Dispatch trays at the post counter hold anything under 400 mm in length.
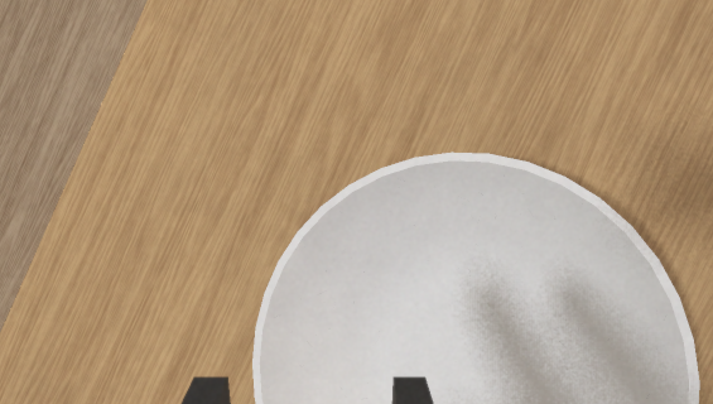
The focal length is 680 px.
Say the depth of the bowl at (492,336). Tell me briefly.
Maybe 270 mm.
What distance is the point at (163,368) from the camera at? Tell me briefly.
Somewhere near 316 mm.
